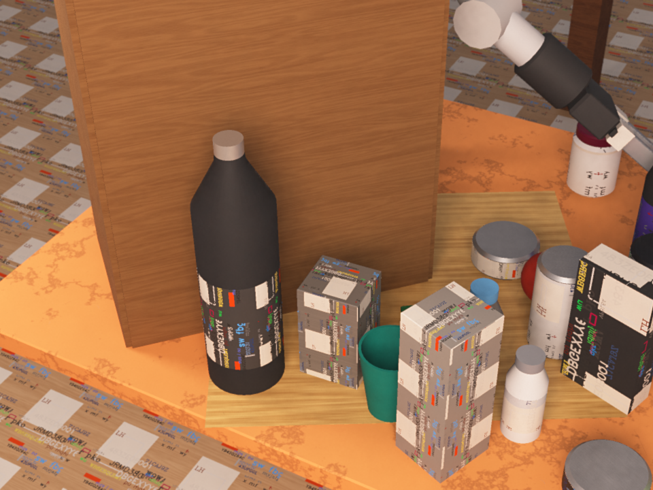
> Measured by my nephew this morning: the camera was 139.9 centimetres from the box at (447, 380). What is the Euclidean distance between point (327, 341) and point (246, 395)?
15.5 centimetres
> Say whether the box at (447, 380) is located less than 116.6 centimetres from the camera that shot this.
no
